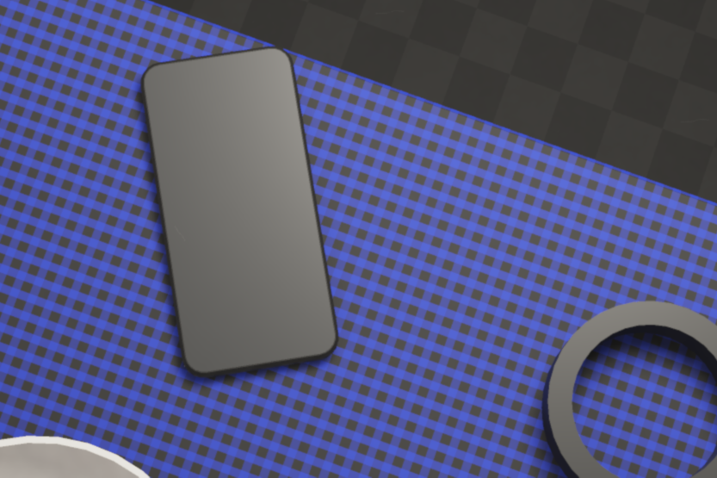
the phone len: 156mm
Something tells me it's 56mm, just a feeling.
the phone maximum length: 156mm
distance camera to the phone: 1152mm
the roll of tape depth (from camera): 1131mm
